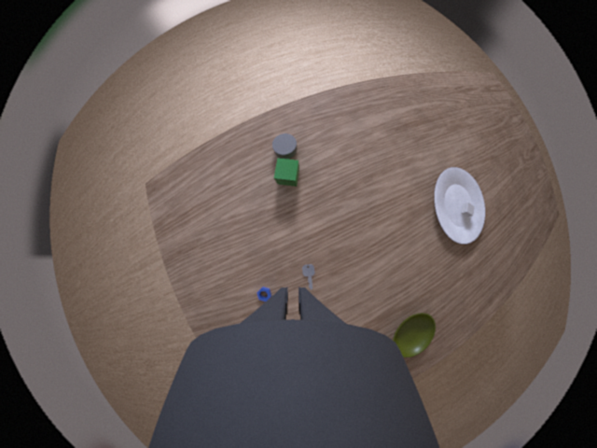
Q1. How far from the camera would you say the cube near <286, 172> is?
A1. 36.4 cm.

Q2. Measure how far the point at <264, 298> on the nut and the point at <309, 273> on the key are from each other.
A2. 10.5 cm.

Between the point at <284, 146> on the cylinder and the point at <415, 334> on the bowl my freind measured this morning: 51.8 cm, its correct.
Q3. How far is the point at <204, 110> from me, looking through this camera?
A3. 143.1 cm.

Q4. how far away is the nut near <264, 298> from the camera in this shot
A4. 37.7 cm.

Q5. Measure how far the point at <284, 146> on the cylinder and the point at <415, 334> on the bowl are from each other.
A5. 51.8 cm.

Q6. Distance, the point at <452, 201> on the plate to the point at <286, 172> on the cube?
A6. 40.1 cm.

